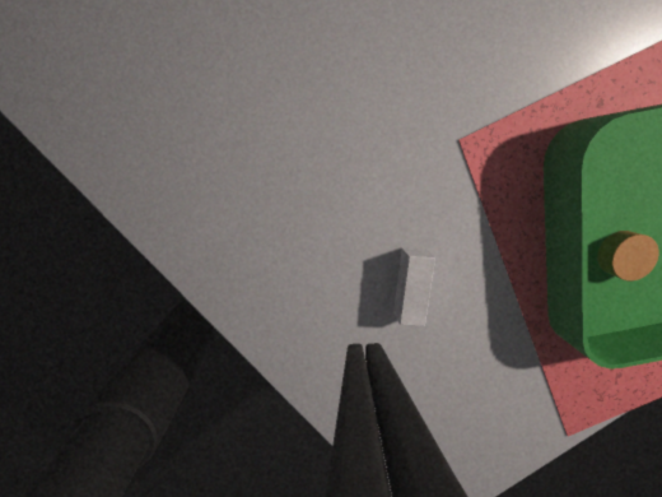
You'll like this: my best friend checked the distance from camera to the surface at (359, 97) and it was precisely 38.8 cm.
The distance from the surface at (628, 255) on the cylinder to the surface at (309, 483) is 148.3 cm.
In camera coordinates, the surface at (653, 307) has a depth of 44.6 cm.
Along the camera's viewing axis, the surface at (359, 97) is 38.8 cm out.
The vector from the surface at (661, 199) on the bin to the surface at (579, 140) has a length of 14.4 cm.
